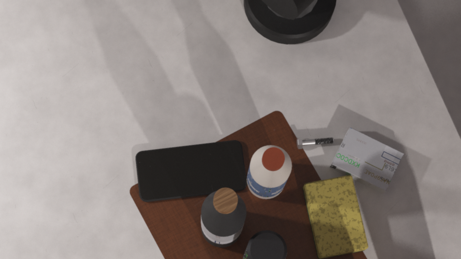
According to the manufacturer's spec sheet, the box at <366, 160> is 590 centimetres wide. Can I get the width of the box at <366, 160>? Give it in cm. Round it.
I think there's been a mix-up: it looks like 9 centimetres, not 590 centimetres.

